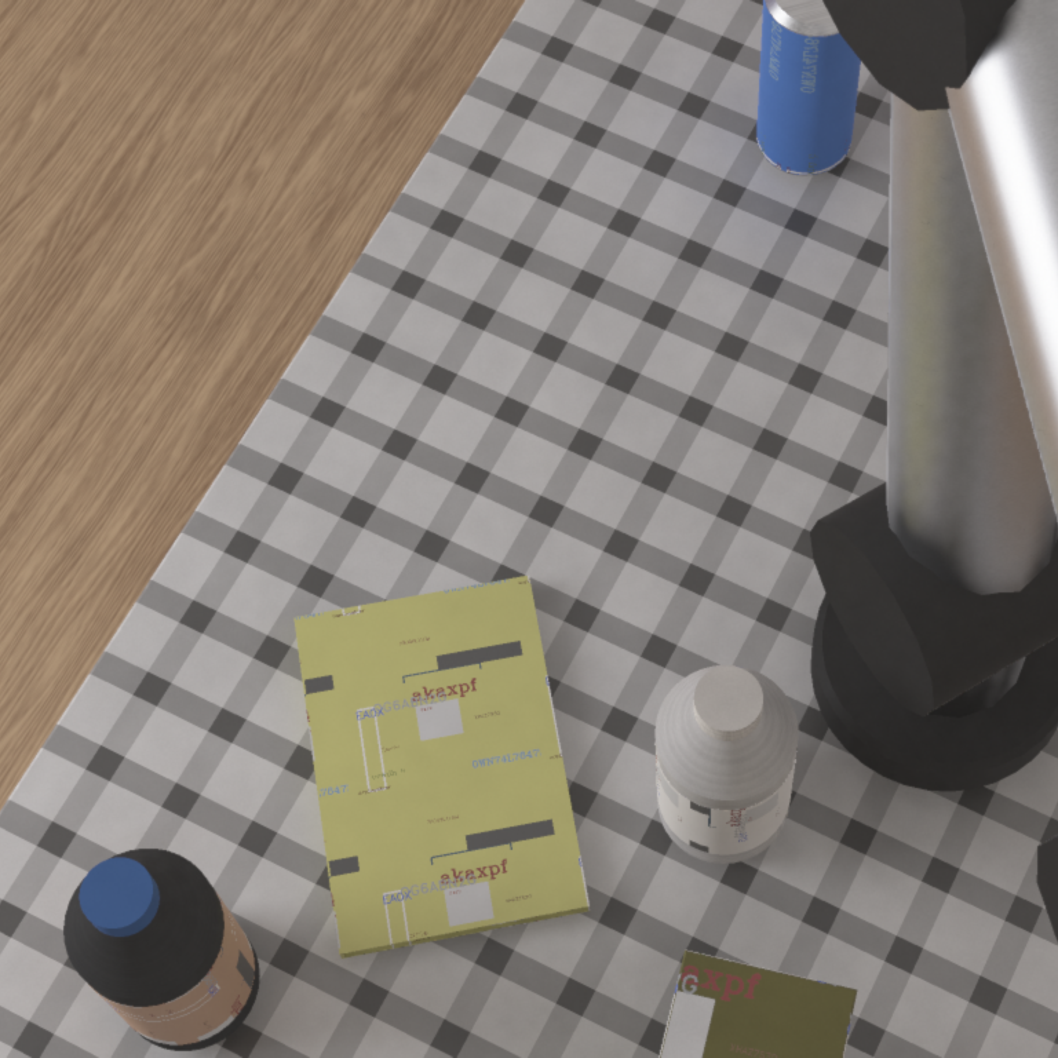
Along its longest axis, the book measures 175 mm.
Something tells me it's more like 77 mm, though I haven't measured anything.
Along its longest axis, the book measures 175 mm.
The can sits 1182 mm from the camera.
